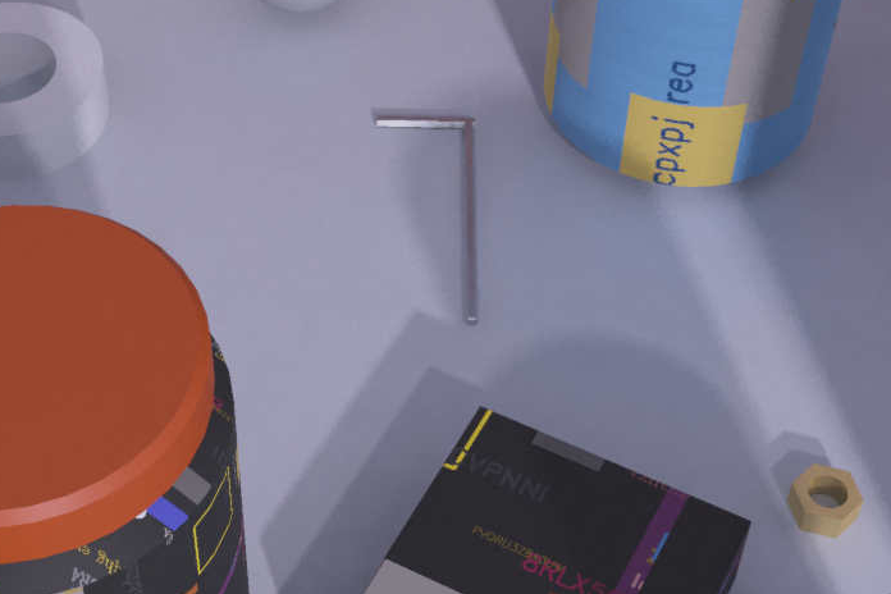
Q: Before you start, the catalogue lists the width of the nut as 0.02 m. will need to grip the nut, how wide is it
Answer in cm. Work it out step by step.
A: Physical size = 2.0 cm (from the question)
There's nothing to calculate: the width is 2.0 cm.
